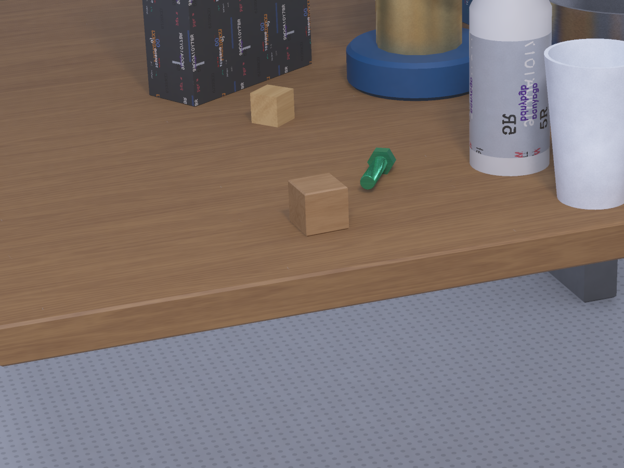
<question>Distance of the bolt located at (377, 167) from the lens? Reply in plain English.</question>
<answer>The range from the camera to the bolt located at (377, 167) is 53.6 inches.</answer>
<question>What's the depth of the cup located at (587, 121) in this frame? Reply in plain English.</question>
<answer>The distance between the lens and the cup located at (587, 121) is 50 inches.</answer>
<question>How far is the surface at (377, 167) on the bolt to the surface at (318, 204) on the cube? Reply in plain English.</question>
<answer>Between the surface at (377, 167) on the bolt and the surface at (318, 204) on the cube, the distance is 4.4 inches.</answer>
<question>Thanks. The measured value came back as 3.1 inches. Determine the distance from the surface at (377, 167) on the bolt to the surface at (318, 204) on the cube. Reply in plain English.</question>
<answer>Straight-line distance, the surface at (377, 167) on the bolt to the surface at (318, 204) on the cube: 3.1 inches.</answer>
